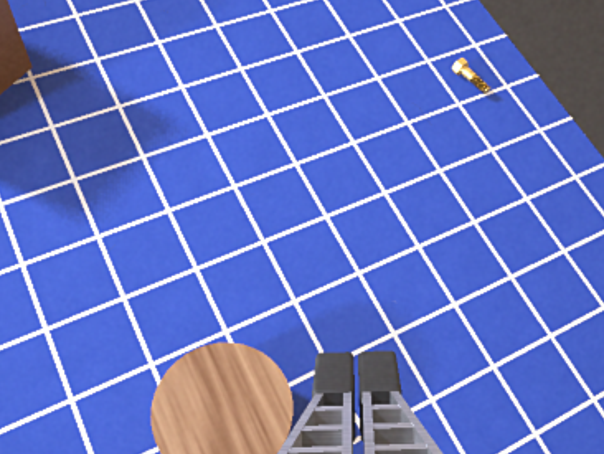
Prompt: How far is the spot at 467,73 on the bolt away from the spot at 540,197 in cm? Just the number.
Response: 7.5

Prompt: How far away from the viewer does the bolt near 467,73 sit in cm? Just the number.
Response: 36.2

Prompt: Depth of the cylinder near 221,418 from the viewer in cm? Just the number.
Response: 25

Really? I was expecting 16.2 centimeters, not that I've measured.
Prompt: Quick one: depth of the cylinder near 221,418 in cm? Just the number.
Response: 25

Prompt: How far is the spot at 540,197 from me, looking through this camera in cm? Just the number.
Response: 33.6

